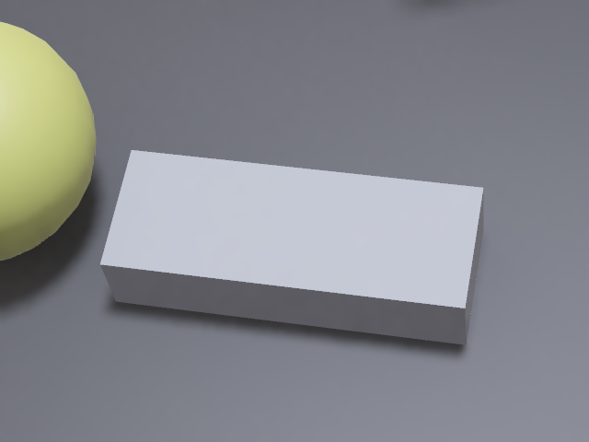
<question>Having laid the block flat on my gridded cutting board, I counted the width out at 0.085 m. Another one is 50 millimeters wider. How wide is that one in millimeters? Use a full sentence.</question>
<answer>That would be 135 millimeters.</answer>
